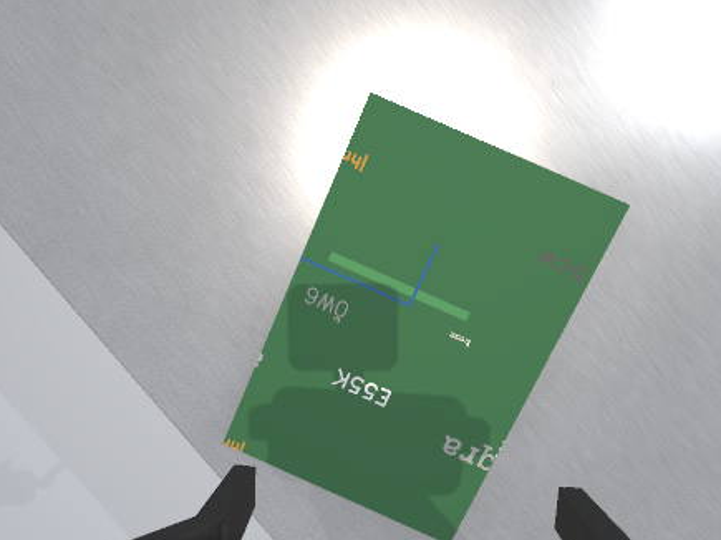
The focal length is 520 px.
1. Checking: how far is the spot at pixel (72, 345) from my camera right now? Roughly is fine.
123 centimetres
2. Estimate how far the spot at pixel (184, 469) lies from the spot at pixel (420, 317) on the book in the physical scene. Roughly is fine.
115 centimetres
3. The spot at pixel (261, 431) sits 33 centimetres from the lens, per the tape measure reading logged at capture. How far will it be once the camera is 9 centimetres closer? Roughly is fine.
24 centimetres
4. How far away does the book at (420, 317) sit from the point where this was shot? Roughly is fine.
32 centimetres
